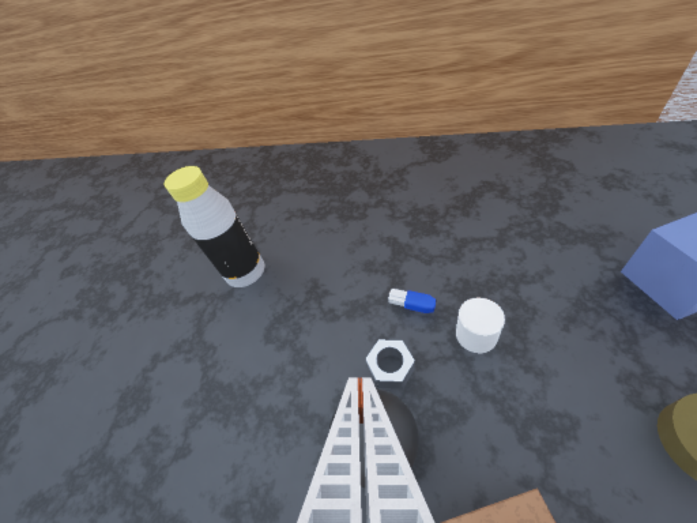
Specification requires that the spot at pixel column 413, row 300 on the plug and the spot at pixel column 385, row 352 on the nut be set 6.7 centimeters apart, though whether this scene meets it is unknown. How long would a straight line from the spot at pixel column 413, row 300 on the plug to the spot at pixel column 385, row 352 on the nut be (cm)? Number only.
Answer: 5.2
